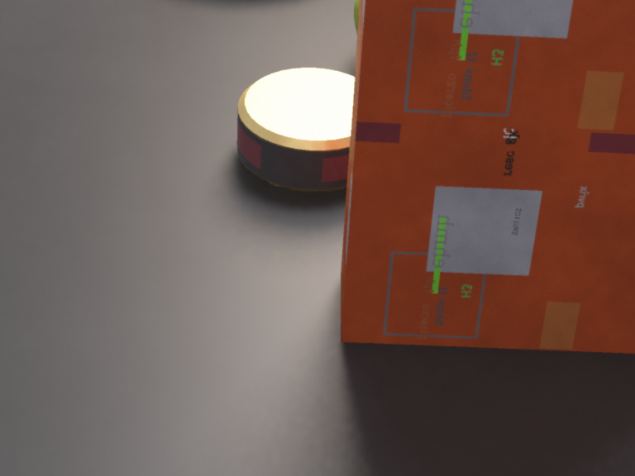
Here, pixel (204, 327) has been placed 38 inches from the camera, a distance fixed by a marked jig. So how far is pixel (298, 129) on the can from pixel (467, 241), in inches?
8.3
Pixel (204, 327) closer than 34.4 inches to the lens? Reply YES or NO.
NO.
